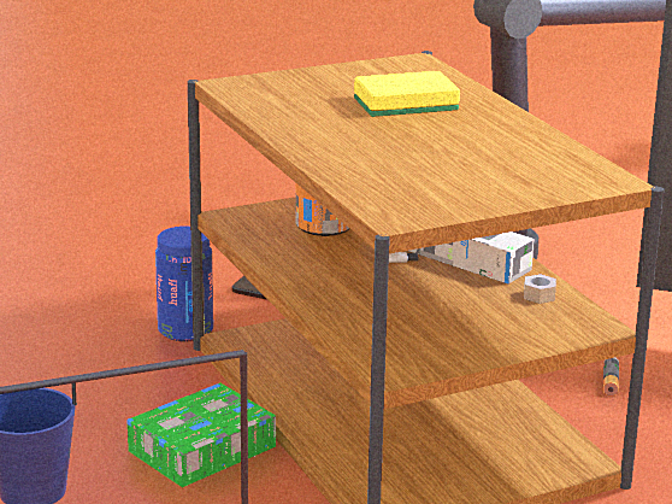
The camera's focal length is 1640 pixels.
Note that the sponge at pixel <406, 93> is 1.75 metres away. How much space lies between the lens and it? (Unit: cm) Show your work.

Distance ≈ 175.0 cm (as stated)
Answer: 175.0 cm
